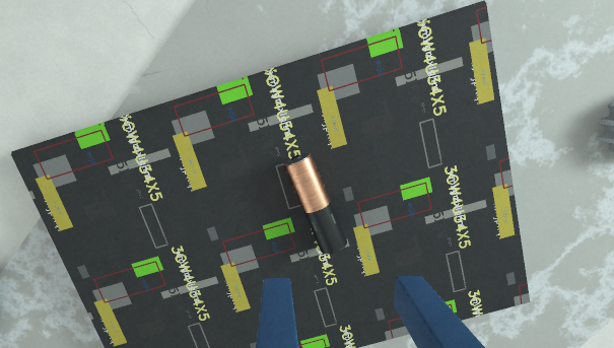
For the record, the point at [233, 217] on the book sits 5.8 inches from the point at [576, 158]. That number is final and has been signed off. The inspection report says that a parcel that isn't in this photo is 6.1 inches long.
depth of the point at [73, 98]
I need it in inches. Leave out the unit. 6.3
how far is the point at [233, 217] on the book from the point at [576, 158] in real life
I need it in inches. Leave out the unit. 5.8
